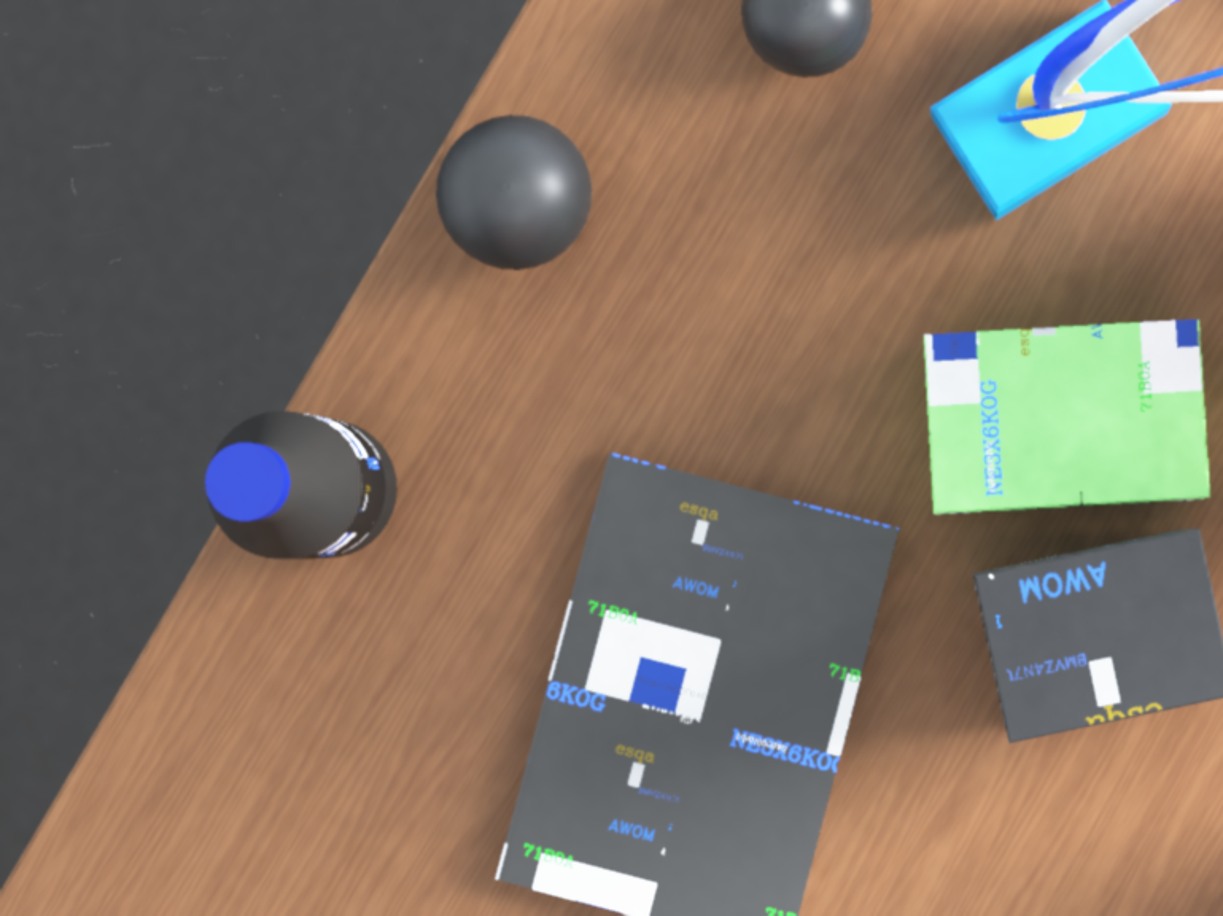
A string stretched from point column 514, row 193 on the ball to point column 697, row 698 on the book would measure 23 centimetres.
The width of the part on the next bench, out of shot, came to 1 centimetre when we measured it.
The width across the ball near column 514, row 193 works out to 7 centimetres.
